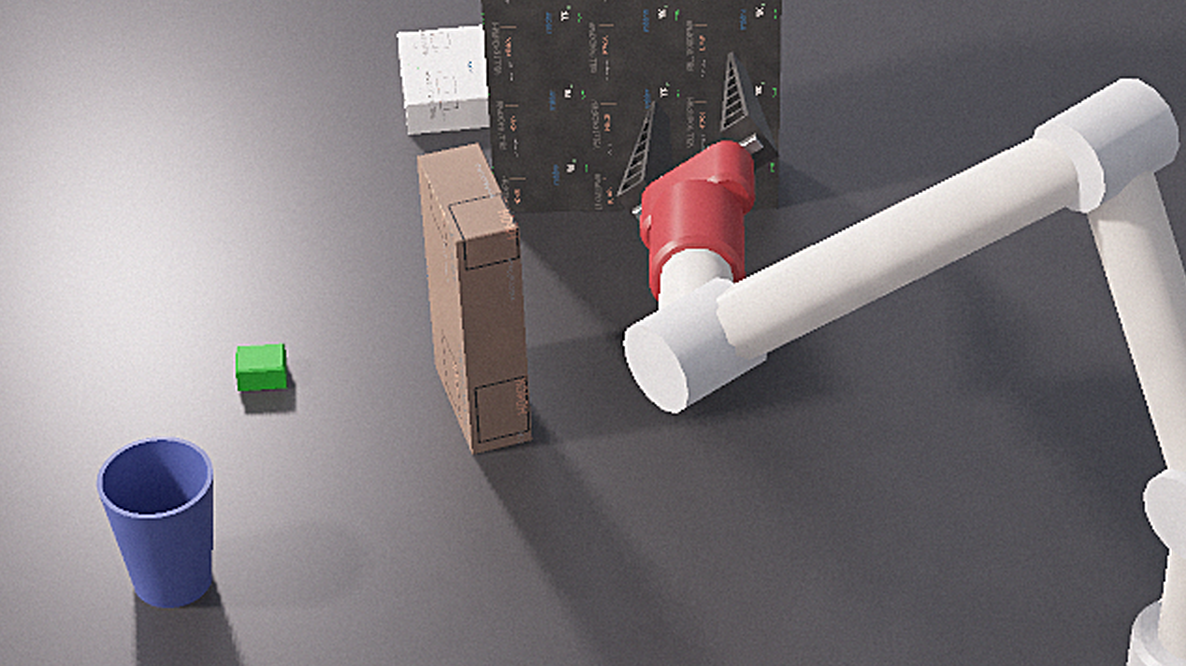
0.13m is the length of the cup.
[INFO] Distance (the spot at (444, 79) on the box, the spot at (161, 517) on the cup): 0.67m.
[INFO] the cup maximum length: 0.13m.
